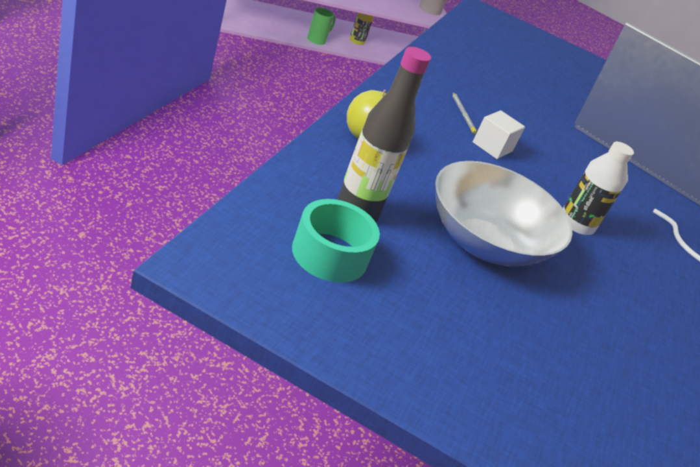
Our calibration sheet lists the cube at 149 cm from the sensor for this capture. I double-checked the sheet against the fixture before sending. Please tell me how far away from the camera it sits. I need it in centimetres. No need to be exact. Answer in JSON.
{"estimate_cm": 149}
